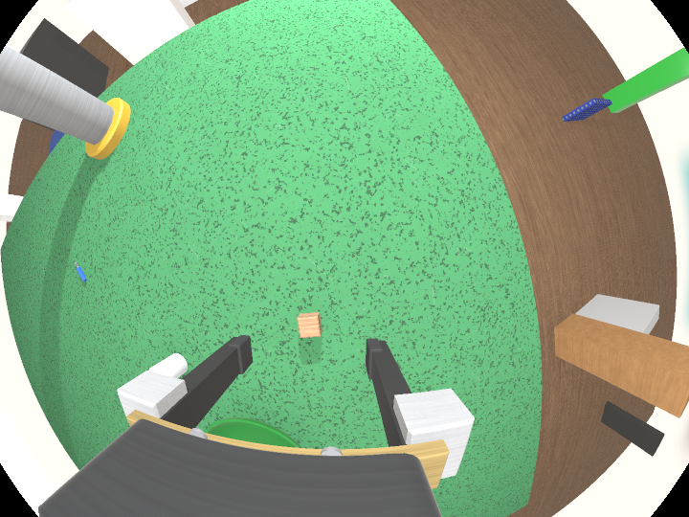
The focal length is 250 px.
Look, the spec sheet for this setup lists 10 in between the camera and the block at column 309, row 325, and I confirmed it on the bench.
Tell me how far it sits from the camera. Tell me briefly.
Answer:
It's 10 in away.
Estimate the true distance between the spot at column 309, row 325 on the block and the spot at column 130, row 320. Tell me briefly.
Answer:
I get 12 in.
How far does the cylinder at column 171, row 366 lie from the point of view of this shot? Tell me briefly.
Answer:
That's 10 in.
